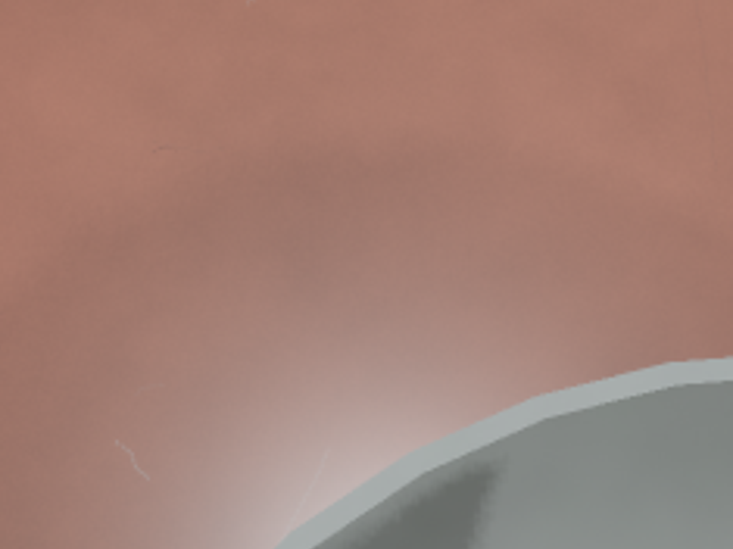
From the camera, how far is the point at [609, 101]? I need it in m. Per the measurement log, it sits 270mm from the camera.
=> 0.27
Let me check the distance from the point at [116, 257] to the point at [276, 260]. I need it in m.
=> 0.031
